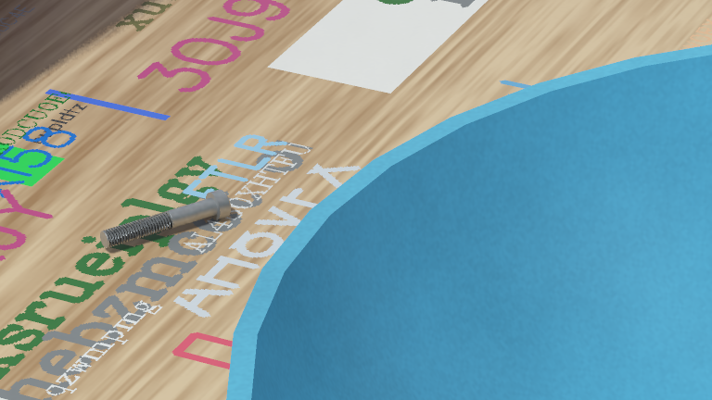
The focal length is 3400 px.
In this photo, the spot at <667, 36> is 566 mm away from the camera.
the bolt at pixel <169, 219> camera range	508 mm
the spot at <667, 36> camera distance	566 mm
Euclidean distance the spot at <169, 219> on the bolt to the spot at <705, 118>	92 mm
